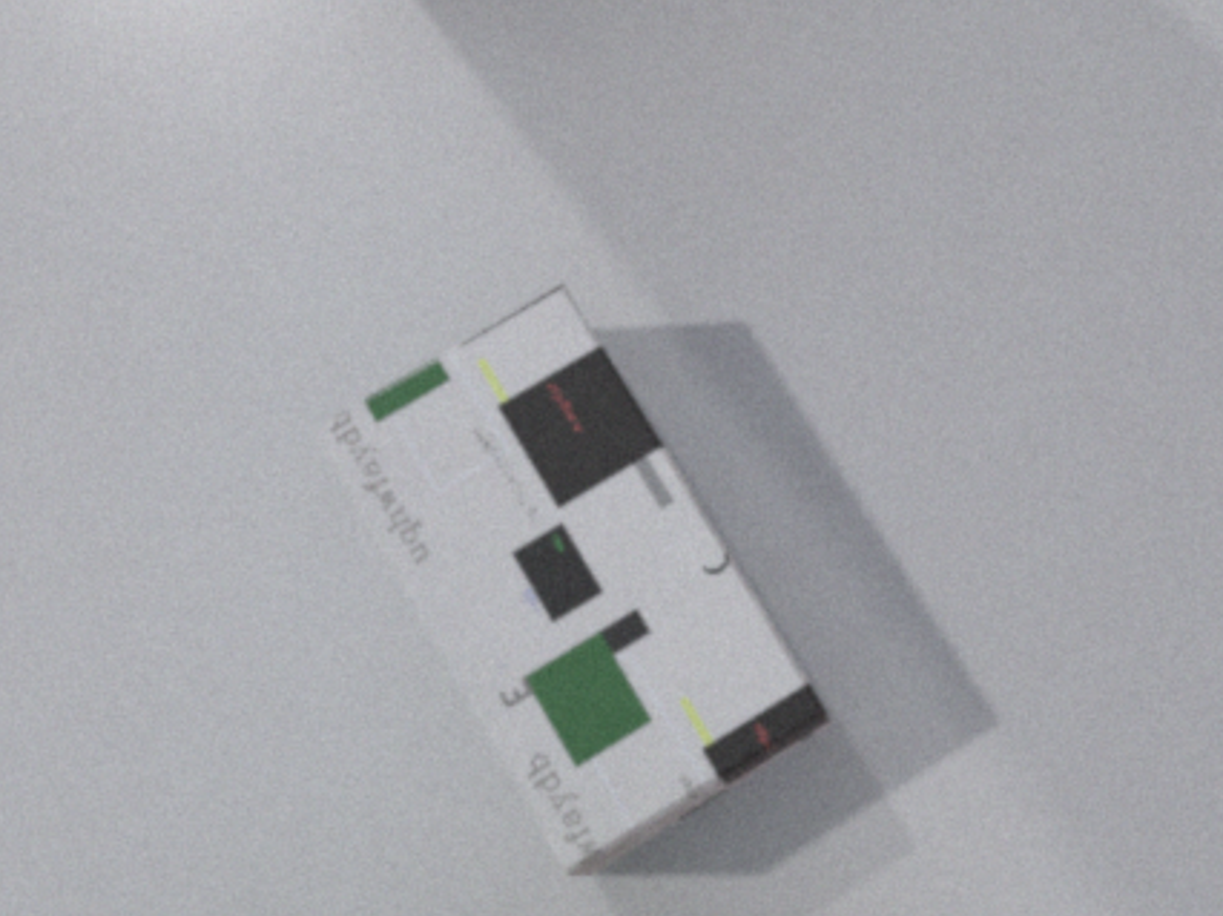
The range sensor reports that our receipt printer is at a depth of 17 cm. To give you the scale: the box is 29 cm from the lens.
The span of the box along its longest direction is 8.1 cm.
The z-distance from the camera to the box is 29 cm.
